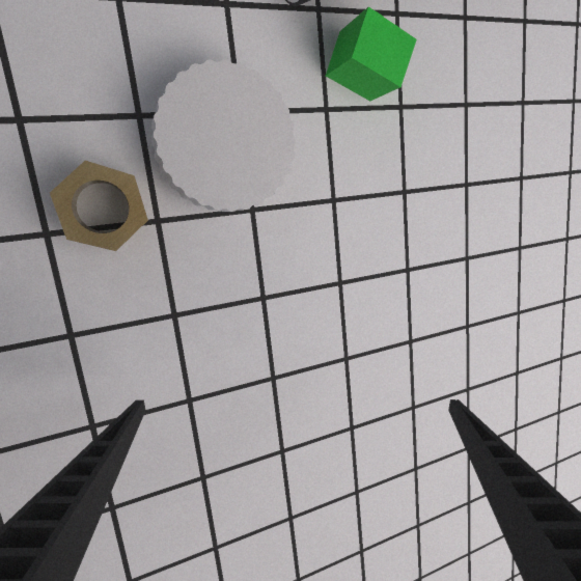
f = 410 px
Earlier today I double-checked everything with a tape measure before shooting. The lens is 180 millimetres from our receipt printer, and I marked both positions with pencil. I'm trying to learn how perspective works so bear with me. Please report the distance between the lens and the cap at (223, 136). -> Roughly 142 millimetres.
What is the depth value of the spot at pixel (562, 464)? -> Somewhere near 270 millimetres.
